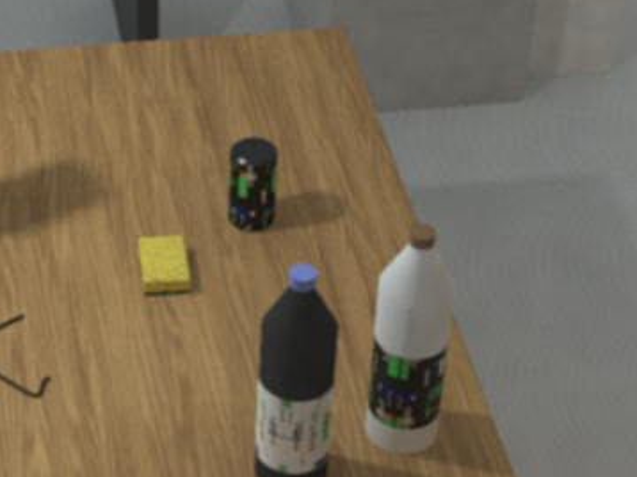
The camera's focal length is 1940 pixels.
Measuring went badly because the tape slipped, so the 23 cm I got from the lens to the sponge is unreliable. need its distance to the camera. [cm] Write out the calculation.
Actual size ≈ 6.5 cm
Edge pixels: (140, 268), (188, 262)
Size in pixels = √((188 − 140)² + (268 − 262)²) = 48 px
Distance from the camera = focal length × actual size ÷ size in pixels = 1940 × 6.5 ÷ 48 = 262.7 cm
